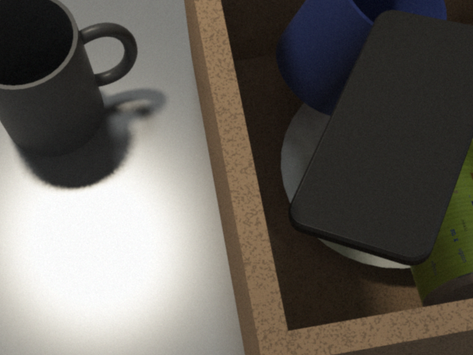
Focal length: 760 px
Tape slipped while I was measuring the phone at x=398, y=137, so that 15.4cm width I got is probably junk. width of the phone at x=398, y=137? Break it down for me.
Depth ≈ 39.3 cm
Edges: (334, 108), (465, 156)
Size in the image = √((465 − 334)² + (156 − 108)²) = 140 px
Real size = depth × size in the image / focal length = 39.3 × 140 / 760 = 7.2 cm
